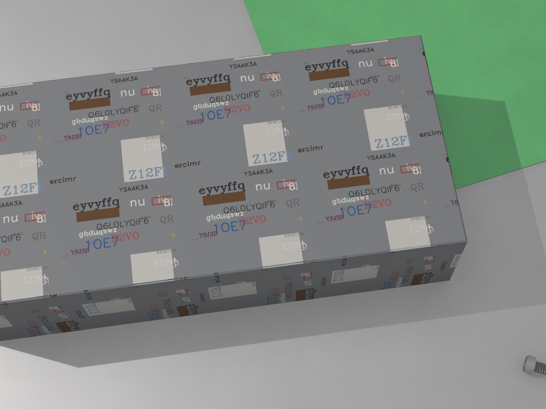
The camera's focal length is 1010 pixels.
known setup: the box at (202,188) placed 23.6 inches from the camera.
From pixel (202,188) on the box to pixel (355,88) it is 4.5 inches.
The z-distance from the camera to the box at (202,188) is 23.6 inches.
